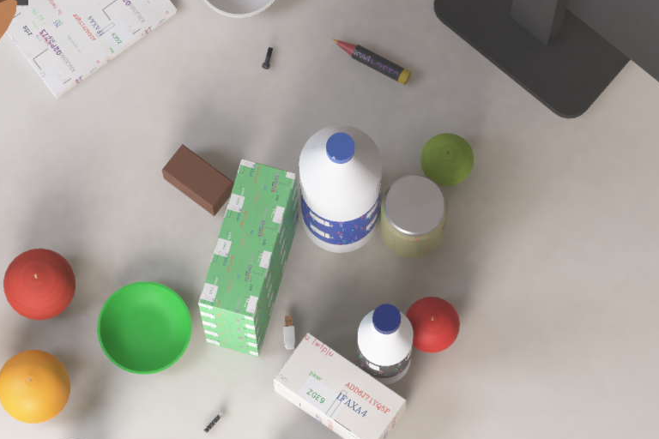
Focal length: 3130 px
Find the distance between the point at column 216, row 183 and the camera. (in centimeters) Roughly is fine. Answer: The camera is 352 centimeters from the point at column 216, row 183.
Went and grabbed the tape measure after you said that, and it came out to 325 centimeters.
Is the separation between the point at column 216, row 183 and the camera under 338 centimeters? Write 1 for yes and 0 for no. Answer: 1
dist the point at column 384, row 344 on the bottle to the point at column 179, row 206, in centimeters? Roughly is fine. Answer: It comes to 32 centimeters.
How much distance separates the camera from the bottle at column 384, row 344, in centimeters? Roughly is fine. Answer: The depth is 309 centimeters.
